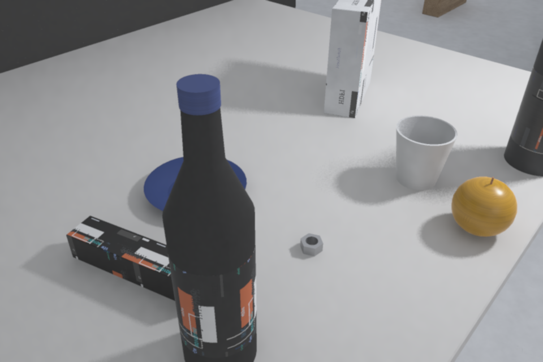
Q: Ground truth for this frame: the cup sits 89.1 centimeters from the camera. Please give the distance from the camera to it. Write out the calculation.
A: Depth ≈ 89.1 cm (from the question)
Answer: 89.1 cm
